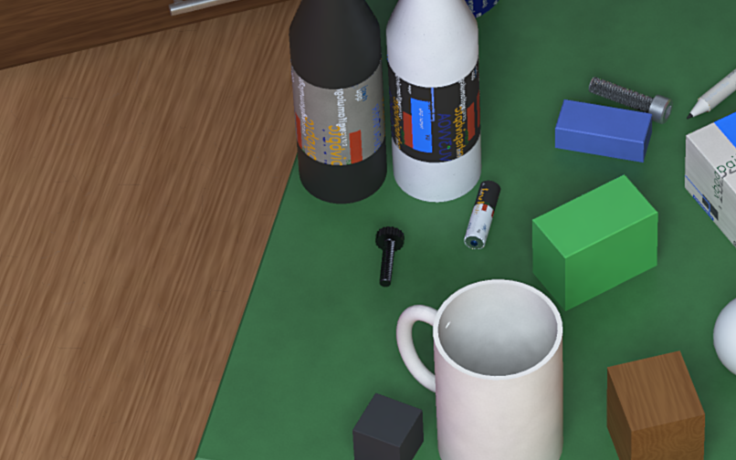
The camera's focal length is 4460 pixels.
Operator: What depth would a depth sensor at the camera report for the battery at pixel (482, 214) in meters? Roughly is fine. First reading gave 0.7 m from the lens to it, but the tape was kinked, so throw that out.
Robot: about 3 m
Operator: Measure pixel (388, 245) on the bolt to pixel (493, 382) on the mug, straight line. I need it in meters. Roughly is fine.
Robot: about 0.2 m
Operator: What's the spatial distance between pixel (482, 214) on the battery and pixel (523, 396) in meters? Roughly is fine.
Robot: about 0.2 m
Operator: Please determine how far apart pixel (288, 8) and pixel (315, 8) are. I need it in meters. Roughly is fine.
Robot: about 1.3 m
